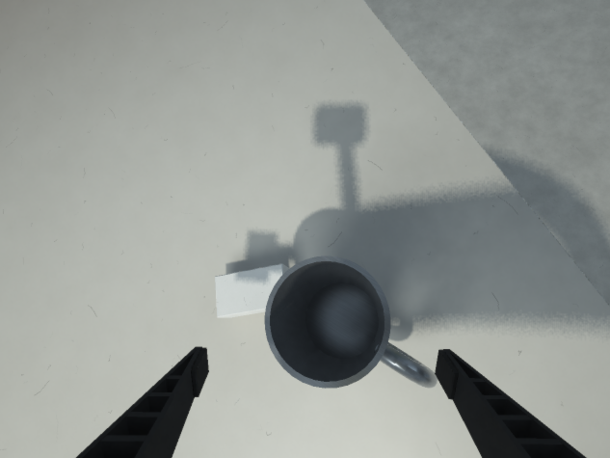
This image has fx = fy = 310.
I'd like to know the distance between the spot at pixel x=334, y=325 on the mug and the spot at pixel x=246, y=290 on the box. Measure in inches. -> 3.2
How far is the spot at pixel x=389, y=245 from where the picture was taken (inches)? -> 10.8
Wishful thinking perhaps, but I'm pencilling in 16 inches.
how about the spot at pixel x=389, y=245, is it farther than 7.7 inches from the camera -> Yep.
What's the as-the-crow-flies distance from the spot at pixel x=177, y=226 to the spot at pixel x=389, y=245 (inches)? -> 8.4
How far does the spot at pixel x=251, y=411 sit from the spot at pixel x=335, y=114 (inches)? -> 11.4
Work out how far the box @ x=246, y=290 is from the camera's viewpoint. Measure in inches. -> 10.3
